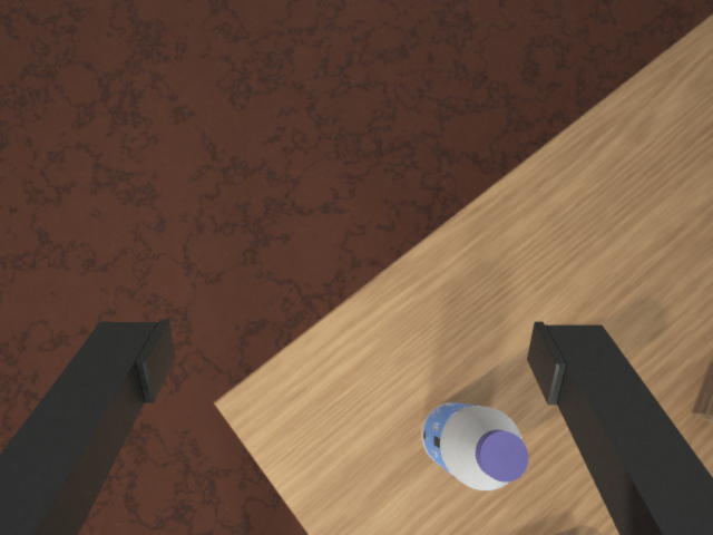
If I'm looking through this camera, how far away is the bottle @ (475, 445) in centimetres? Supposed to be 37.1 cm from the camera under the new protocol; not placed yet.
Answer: 35 cm
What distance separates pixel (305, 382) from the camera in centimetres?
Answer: 49.4 cm
